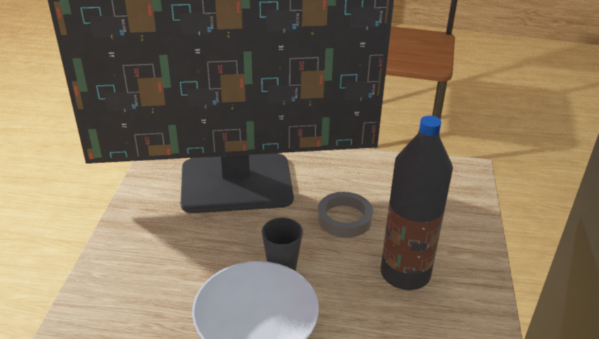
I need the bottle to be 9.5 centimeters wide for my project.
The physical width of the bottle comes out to 8.4 centimeters.
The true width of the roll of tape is 10.3 centimeters.
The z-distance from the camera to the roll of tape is 117.3 centimeters.
